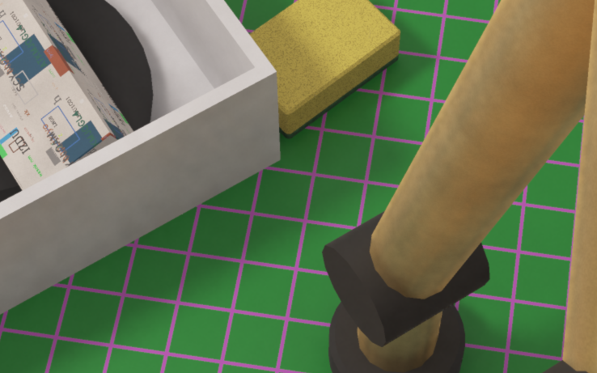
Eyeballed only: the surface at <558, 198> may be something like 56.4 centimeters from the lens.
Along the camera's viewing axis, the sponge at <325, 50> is 112.8 centimeters out.
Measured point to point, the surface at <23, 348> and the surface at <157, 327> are 9.1 centimeters apart.
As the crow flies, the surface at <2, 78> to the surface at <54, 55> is 4 centimeters.
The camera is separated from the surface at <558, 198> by 111.1 centimeters.
